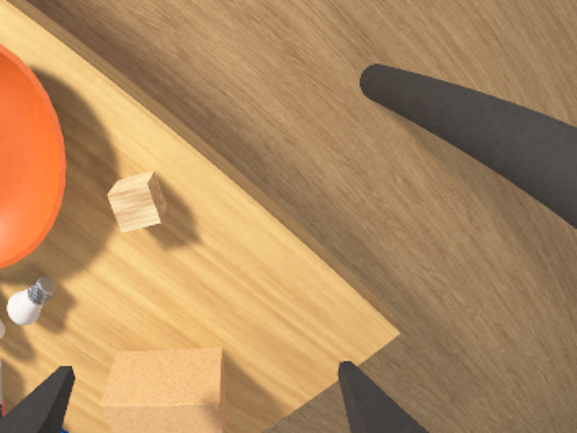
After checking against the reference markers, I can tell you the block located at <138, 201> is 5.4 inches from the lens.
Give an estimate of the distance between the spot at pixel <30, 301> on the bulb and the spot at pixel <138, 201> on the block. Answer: 2.6 inches
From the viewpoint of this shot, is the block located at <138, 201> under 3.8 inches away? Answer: no
